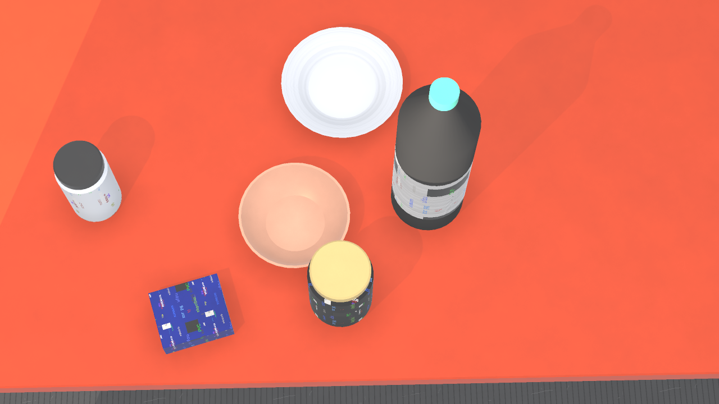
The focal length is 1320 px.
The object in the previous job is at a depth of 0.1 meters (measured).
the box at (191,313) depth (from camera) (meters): 1.52
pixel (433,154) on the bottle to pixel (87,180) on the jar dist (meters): 0.4
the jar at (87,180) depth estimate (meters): 1.48
